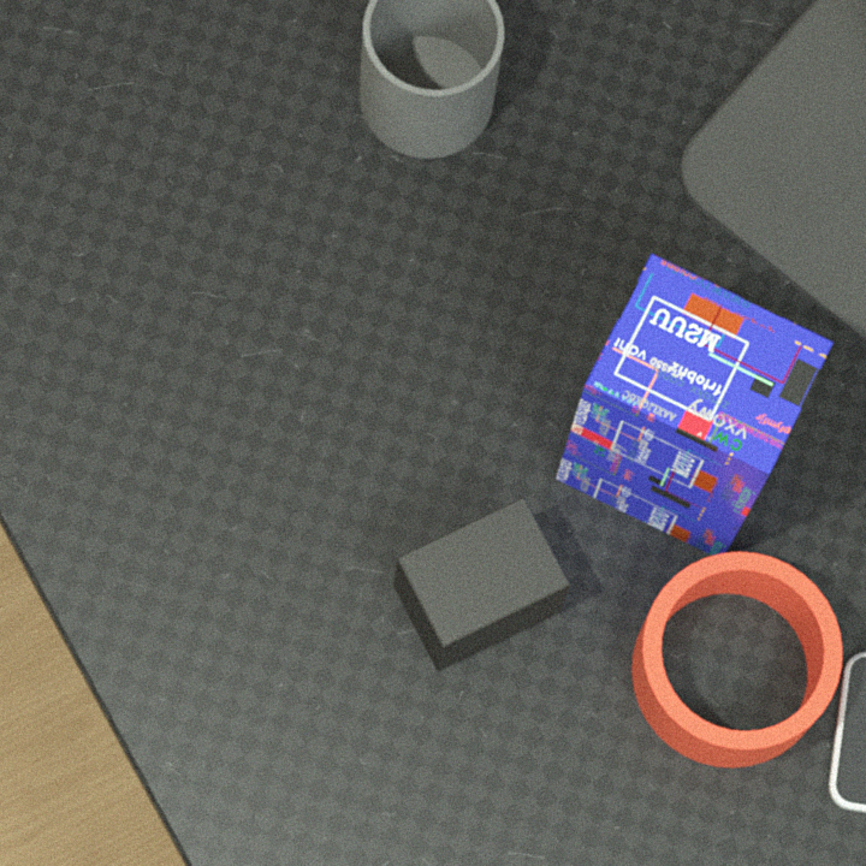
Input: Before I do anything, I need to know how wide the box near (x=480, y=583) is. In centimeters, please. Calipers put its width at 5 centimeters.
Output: 5 centimeters
